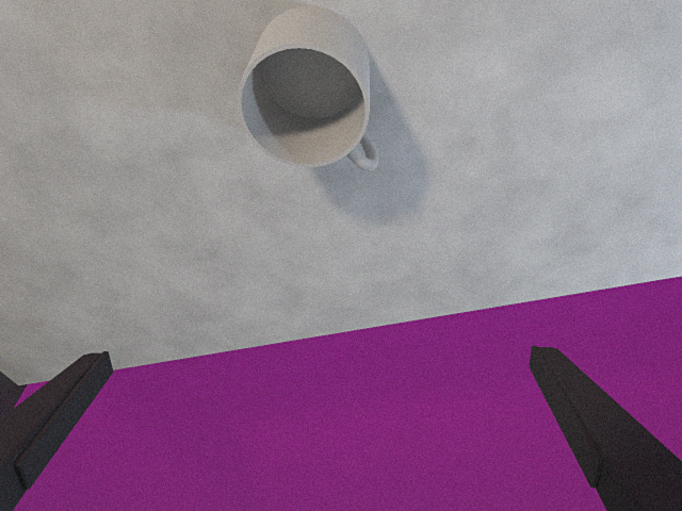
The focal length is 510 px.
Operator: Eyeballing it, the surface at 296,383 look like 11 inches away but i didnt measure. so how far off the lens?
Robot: 73.2 inches
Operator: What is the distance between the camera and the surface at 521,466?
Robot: 87 inches
